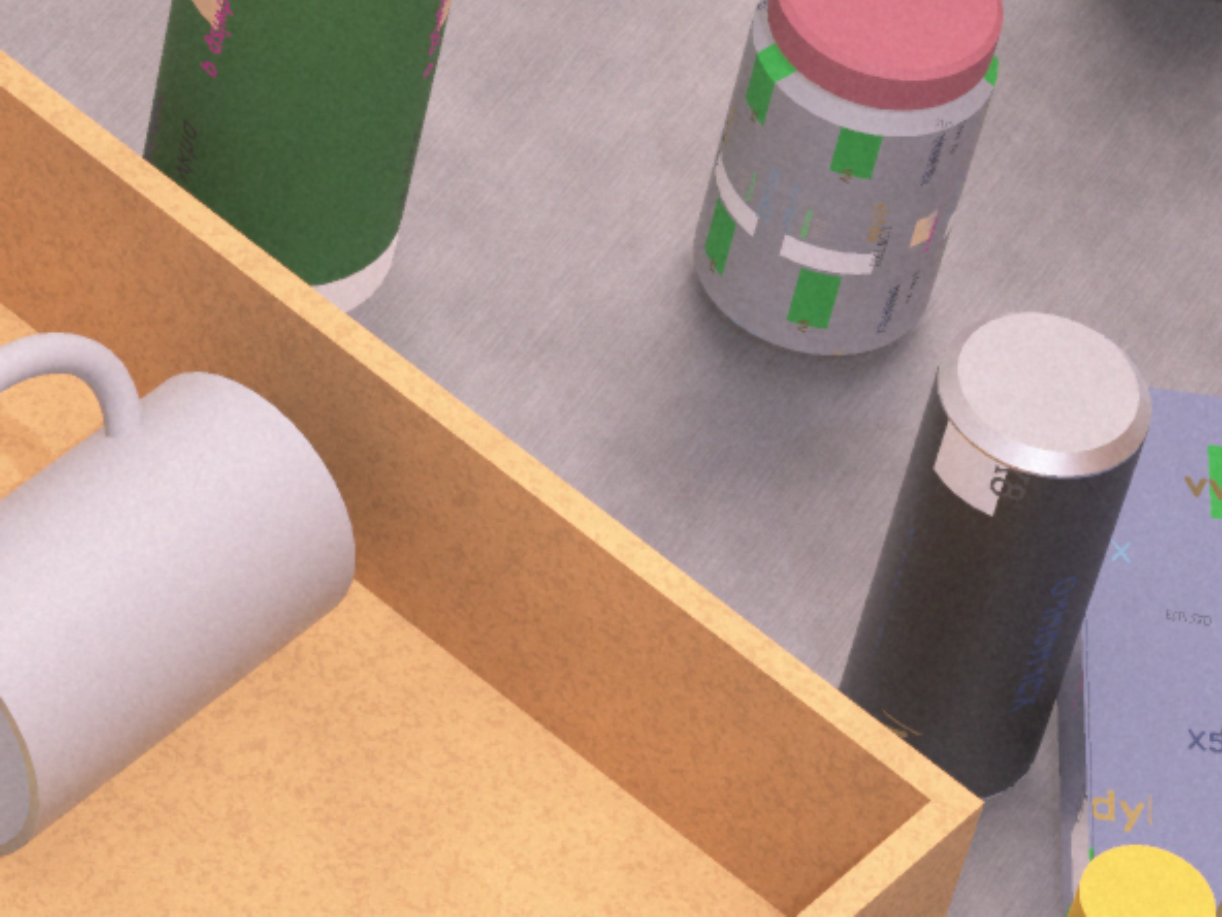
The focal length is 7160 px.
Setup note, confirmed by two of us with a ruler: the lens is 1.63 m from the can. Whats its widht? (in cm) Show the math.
Distance from the camera ≈ 163.0 cm (as stated)
Edges: (891, 513), (1094, 583)
Span in pixels = √((1094 - 891)² + (583 - 513)²) = 215 px
Physical span = distance from the camera × span in pixels / focal length = 163.0 × 215 / 7160 = 4.9 cm
